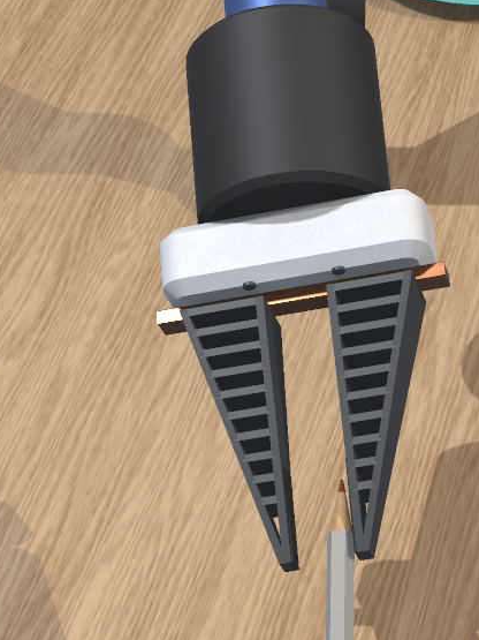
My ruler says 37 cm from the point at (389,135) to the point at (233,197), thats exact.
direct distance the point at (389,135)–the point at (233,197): 37 cm
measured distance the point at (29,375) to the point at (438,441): 16.3 cm
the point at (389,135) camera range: 123 cm
